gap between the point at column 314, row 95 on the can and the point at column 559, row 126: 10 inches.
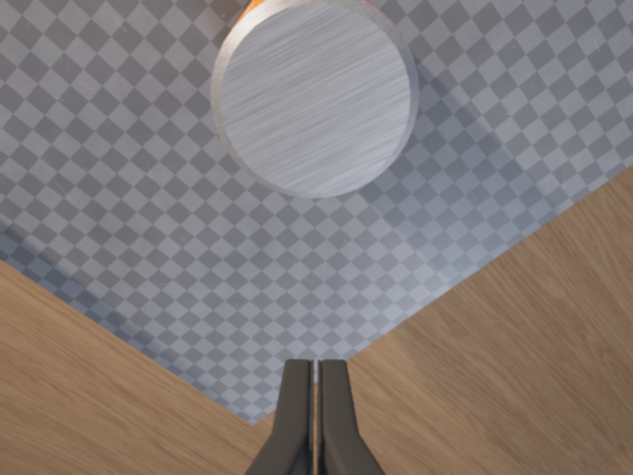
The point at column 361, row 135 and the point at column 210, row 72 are 6.8 inches apart.
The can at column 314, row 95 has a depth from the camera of 9 inches.
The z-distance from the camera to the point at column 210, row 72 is 14.2 inches.
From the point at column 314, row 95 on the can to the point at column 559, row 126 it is 10 inches.
